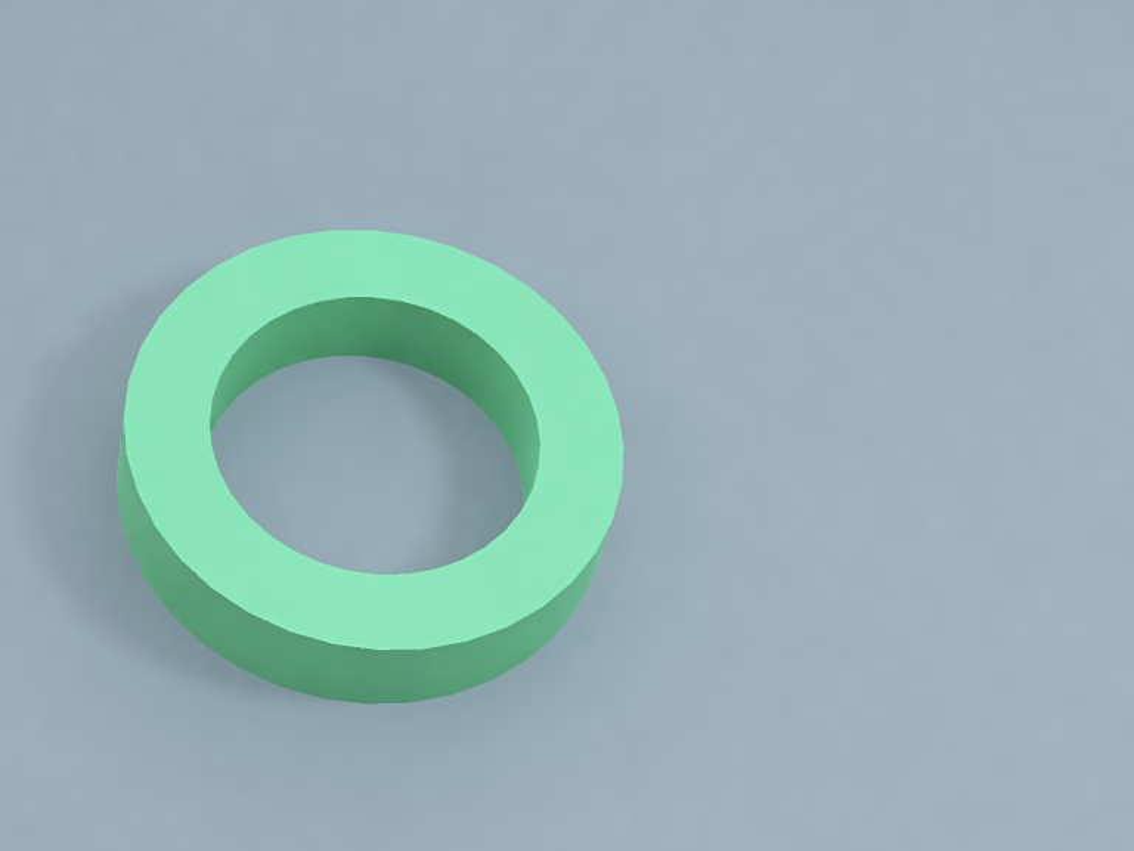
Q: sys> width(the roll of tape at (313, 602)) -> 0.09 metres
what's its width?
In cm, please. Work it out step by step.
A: Actual size = 9.0 cm (given)
Answer: 9.0 cm
